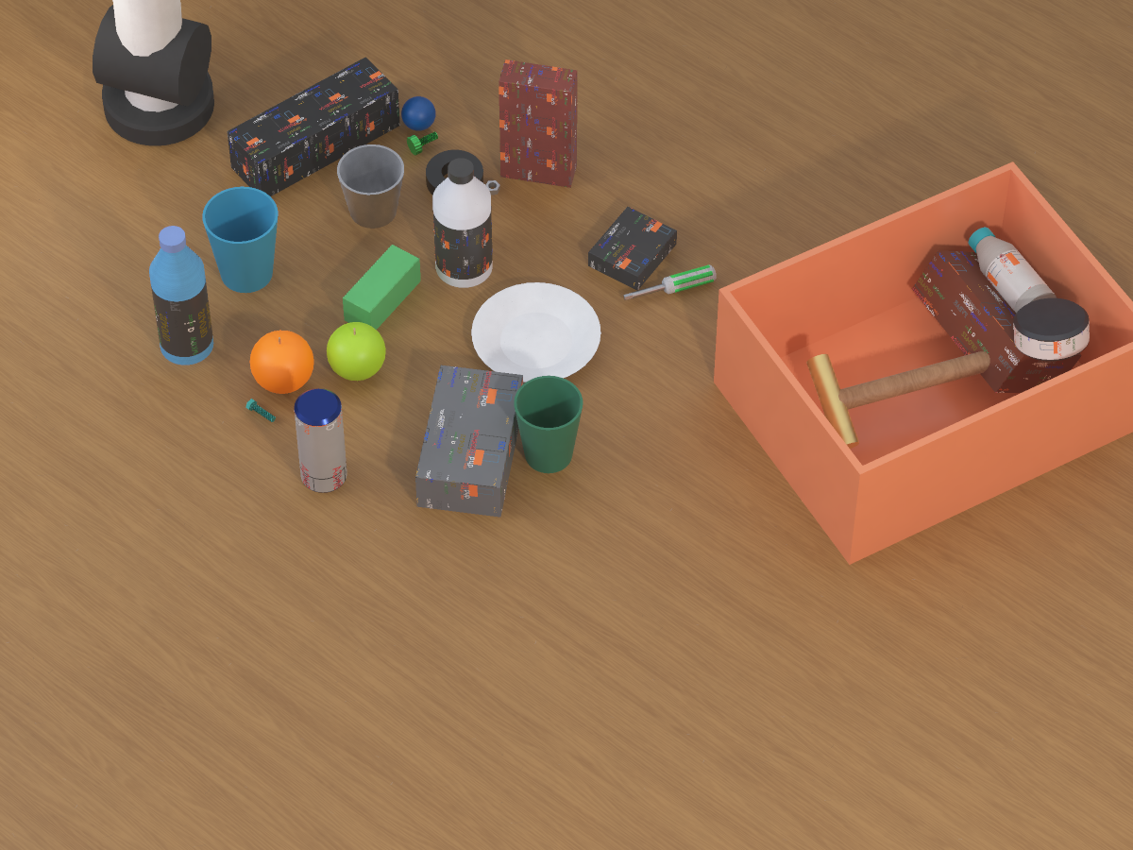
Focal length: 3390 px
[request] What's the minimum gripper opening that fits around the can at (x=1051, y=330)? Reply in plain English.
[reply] About 0.3 feet.
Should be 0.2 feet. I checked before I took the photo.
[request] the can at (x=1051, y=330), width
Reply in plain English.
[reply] 0.2 feet, going by the figure you gave.
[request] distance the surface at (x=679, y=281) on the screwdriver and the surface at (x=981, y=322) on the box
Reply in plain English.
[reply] I get 0.9 feet.
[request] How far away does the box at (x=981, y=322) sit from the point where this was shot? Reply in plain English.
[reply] It's 9.4 feet away.
